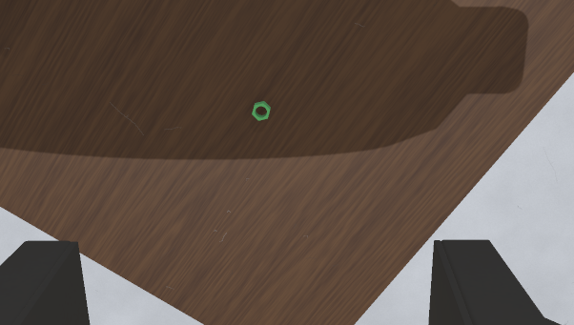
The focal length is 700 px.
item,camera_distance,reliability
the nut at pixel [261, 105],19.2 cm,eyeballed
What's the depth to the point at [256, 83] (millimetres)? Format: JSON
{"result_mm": 407}
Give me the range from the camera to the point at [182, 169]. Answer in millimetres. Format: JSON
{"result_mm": 428}
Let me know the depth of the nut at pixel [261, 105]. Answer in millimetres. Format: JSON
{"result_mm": 406}
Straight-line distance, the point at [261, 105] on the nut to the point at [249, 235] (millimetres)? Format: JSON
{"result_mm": 88}
